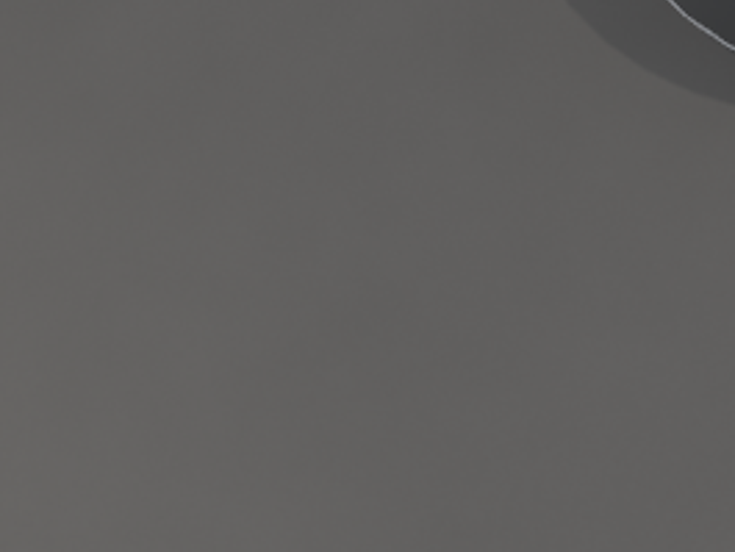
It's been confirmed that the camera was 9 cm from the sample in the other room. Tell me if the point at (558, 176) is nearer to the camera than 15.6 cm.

No

